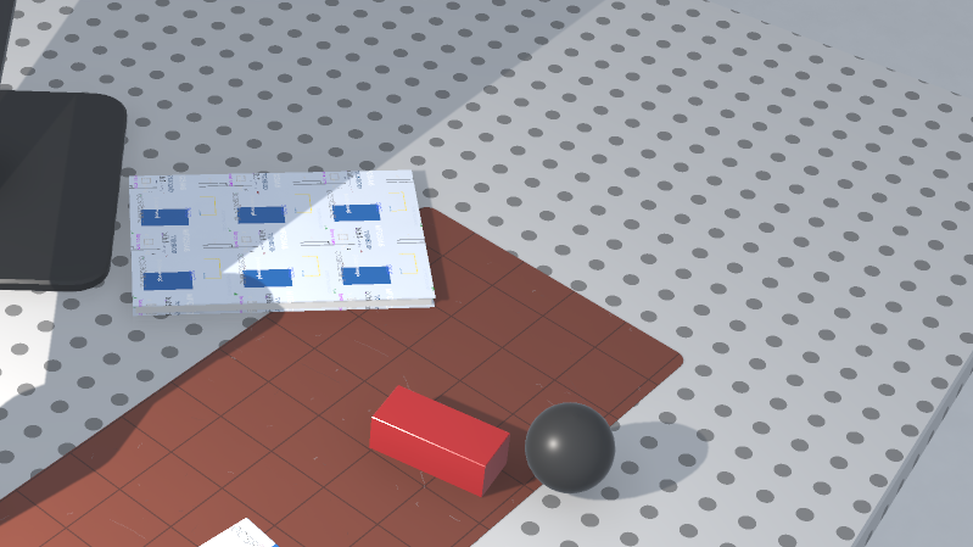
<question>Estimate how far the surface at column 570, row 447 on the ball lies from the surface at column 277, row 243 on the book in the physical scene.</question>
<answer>0.3 metres</answer>
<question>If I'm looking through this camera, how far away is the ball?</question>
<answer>1.42 metres</answer>
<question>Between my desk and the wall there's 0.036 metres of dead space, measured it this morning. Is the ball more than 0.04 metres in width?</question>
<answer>yes</answer>
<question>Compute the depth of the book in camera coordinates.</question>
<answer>1.62 metres</answer>
